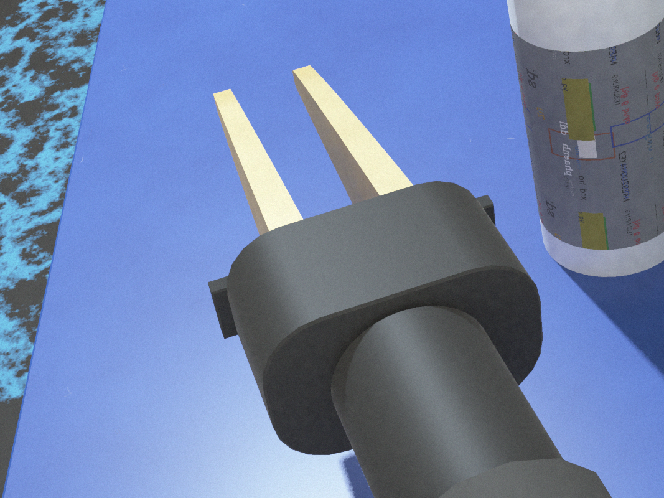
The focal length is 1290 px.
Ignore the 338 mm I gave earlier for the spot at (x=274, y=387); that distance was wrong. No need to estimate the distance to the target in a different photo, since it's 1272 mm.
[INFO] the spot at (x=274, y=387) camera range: 346 mm
